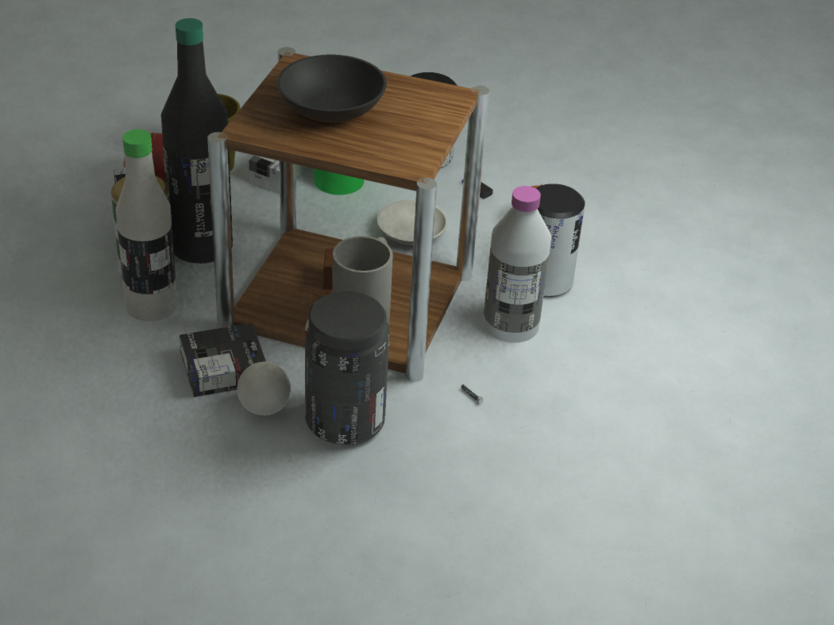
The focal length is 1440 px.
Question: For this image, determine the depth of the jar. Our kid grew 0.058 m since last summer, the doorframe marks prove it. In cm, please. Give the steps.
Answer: Physical size ≈ 8.2 cm
Edge pixels: (305, 368), (387, 368)
Size in the image = 387 - 305 = 82 px
Distance from the camera = focal length · physical size / size in the image = 1440 · 8.2 / 82 = 144.0 cm
